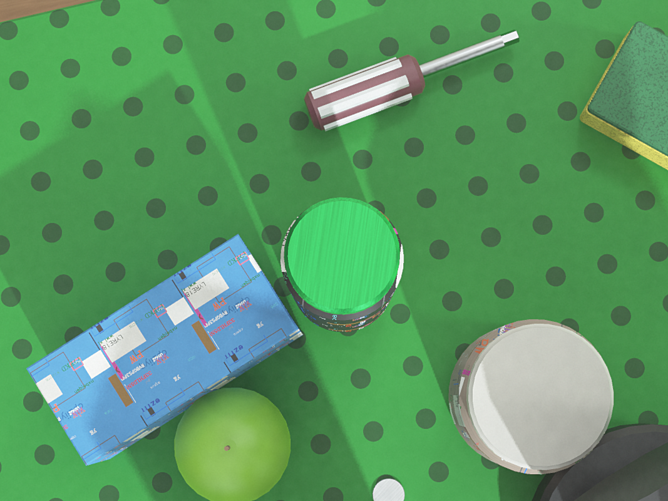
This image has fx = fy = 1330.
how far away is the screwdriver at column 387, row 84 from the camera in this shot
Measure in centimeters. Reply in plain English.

Around 77.5 cm.

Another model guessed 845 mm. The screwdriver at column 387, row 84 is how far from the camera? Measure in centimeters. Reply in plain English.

Roughly 77.5 cm from the viewpoint.

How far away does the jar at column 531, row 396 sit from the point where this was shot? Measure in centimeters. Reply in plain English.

About 68.3 cm from the camera.

